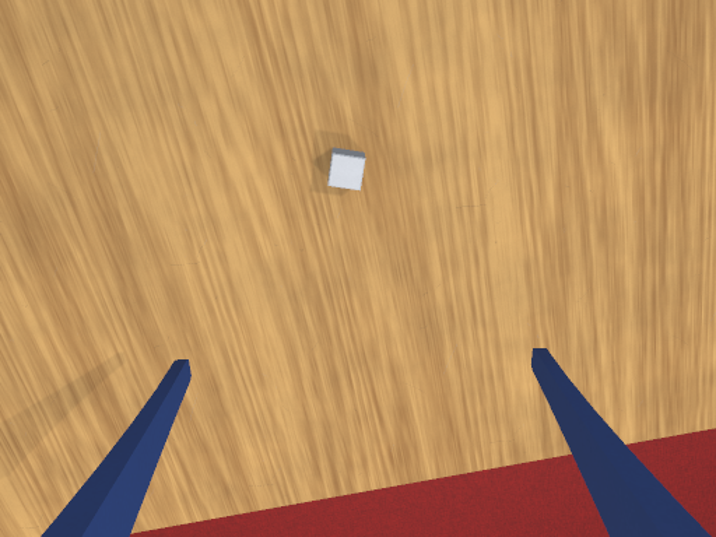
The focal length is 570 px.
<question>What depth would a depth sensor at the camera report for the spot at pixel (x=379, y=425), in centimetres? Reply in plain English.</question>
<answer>I'd estimate 53.6 centimetres.</answer>
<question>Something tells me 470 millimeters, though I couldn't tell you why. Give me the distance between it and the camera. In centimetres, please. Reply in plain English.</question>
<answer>I'd say 53.6 centimetres.</answer>
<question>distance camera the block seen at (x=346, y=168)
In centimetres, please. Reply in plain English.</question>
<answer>41.9 centimetres.</answer>
